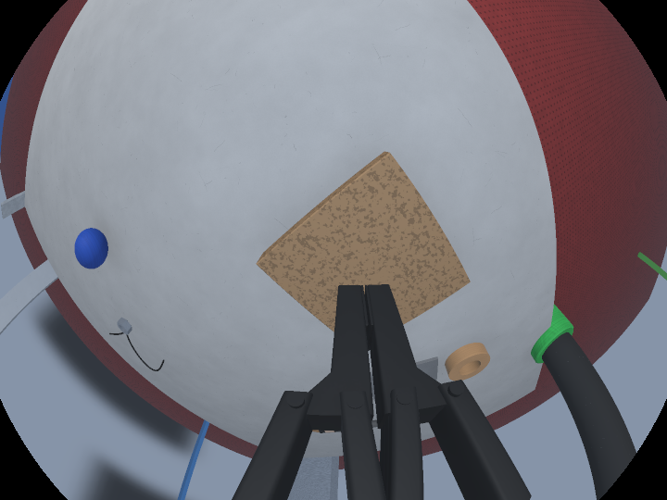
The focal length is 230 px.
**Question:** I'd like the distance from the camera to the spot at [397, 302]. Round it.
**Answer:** Approx. 18 cm

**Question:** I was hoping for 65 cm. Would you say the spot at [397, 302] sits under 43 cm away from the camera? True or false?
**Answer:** True

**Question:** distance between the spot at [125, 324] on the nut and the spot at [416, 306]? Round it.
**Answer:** Approx. 43 cm

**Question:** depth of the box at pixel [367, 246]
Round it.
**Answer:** Approx. 15 cm

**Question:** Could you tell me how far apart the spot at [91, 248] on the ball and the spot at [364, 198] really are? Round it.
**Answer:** Approx. 30 cm

